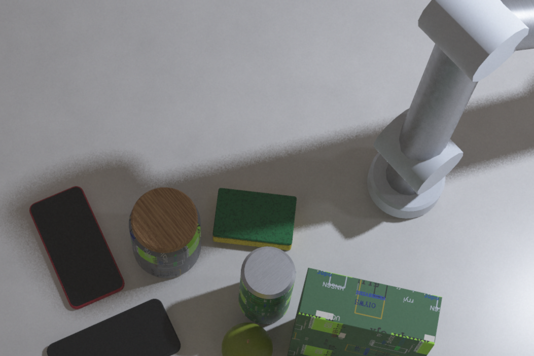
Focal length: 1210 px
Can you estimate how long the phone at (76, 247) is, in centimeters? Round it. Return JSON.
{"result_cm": 16}
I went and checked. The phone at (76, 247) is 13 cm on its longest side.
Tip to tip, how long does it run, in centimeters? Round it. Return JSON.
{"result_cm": 13}
